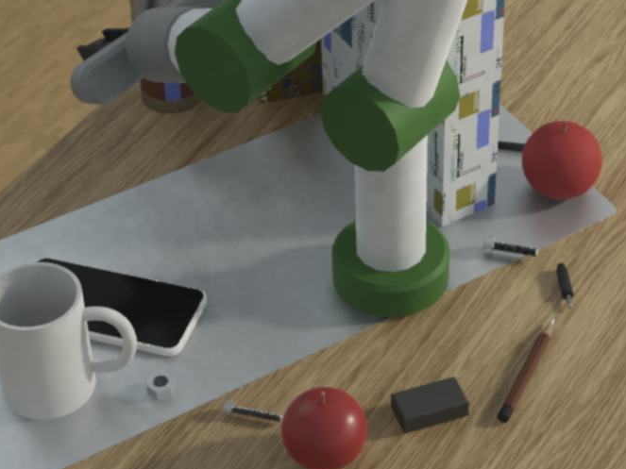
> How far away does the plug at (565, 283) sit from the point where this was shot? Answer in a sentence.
It's roughly 1.43 m from the lens.
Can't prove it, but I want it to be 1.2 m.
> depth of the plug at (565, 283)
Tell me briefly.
Looks like 1.43 m.
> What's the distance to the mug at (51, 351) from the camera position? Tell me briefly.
Looks like 1.31 m.
